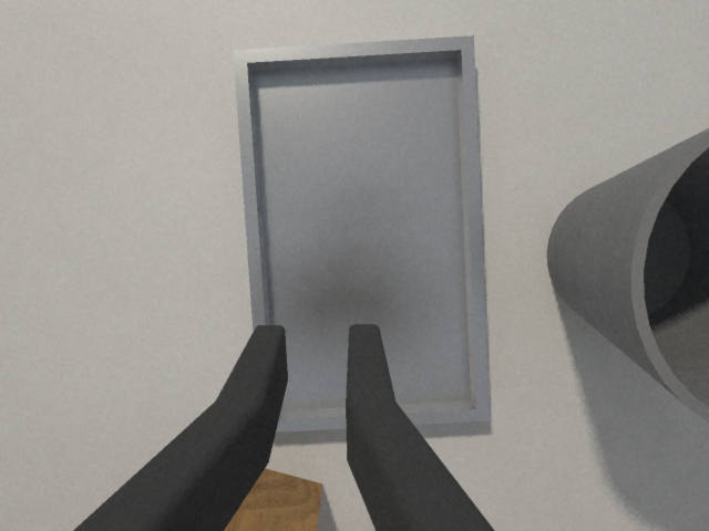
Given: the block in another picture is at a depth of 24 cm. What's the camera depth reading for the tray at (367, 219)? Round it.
22 cm
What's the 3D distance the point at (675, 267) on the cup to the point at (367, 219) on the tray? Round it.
13 cm
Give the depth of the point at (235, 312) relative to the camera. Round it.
23 cm
